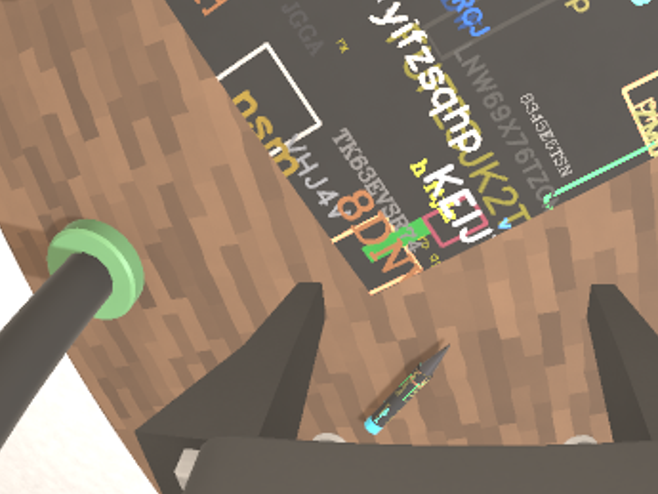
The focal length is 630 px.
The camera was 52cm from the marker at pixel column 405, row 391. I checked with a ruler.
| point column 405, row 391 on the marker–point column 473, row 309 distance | 9.6cm |
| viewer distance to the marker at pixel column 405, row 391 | 52cm |
